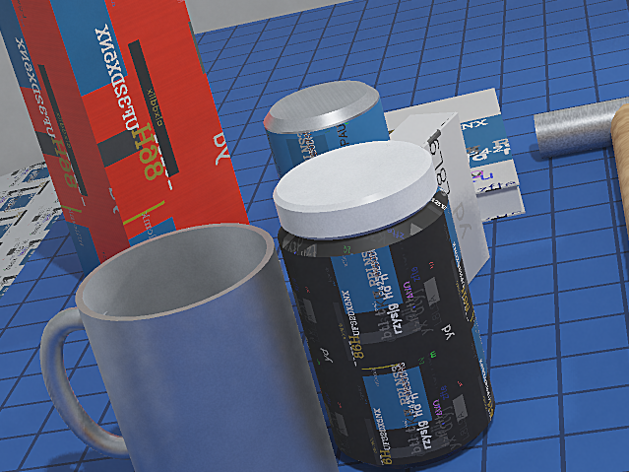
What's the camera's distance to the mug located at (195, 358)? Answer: about 21.1in
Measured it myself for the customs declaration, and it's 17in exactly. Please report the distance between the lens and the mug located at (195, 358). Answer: 17in
